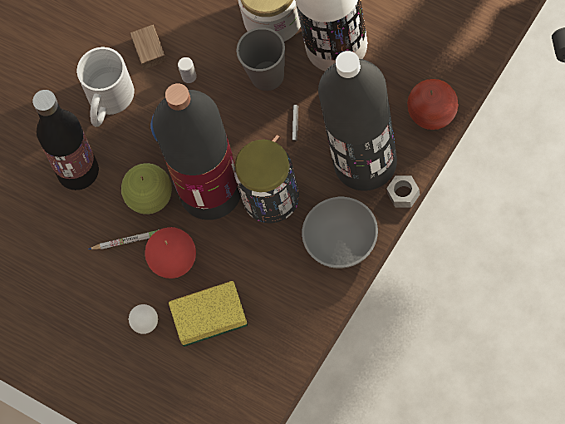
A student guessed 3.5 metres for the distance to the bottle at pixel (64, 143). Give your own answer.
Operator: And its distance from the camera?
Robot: About 3 metres.
